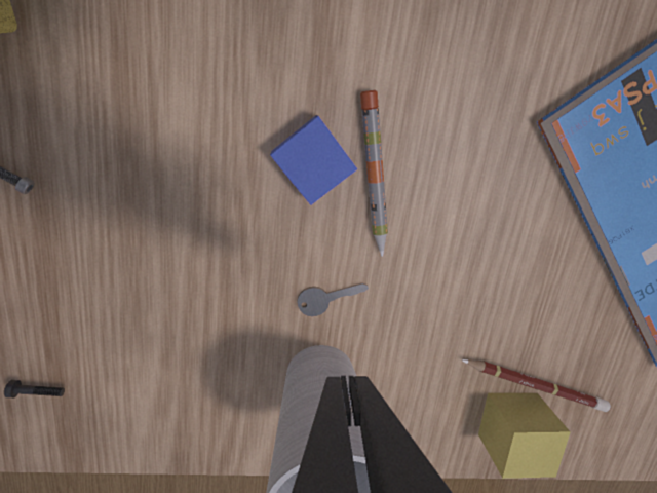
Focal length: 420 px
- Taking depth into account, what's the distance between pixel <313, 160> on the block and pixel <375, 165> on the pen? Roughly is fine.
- 4cm
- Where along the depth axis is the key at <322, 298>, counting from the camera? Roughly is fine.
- 27cm
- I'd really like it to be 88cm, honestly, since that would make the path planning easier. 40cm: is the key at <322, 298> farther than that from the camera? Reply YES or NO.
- NO
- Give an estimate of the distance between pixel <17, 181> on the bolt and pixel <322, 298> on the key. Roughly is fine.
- 19cm
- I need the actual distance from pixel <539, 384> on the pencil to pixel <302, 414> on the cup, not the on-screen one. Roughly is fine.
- 19cm
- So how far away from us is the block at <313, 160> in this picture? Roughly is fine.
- 23cm
